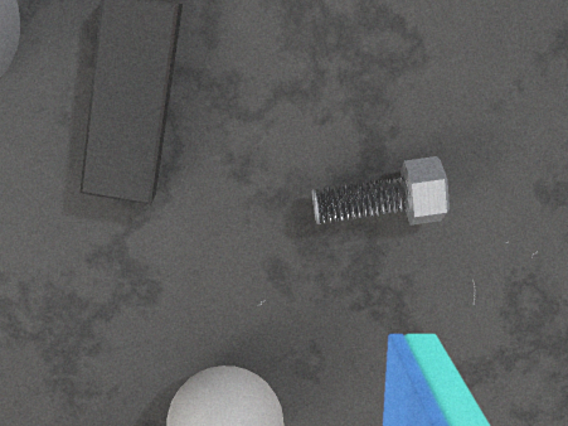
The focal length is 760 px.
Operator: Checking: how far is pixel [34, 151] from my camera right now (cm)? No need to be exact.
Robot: 25cm
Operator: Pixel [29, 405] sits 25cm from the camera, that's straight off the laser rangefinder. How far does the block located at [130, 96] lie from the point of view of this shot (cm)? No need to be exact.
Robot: 21cm
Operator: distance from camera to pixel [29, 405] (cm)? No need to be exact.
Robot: 25cm
